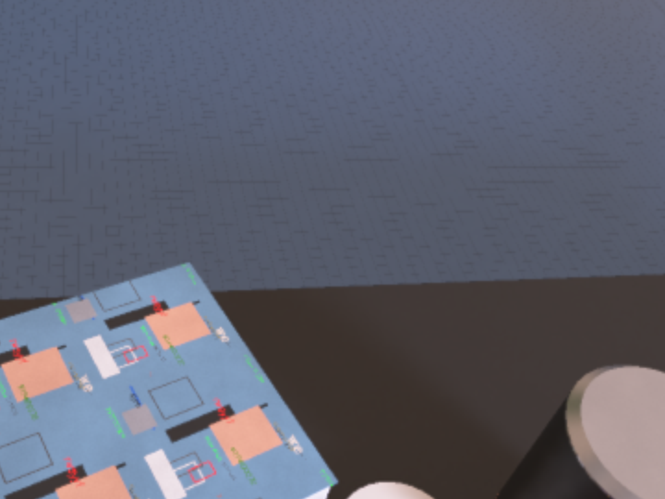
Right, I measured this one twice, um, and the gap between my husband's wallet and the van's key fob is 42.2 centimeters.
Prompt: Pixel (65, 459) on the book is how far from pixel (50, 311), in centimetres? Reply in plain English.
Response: Measured in 3D, the distance from pixel (65, 459) on the book to pixel (50, 311) is 8.5 centimeters.

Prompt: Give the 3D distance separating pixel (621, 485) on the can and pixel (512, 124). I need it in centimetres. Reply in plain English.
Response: Pixel (621, 485) on the can and pixel (512, 124) are 211.5 centimeters apart.

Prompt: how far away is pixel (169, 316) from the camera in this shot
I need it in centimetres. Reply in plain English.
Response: The camera sees pixel (169, 316) at a depth of 38.8 centimeters.

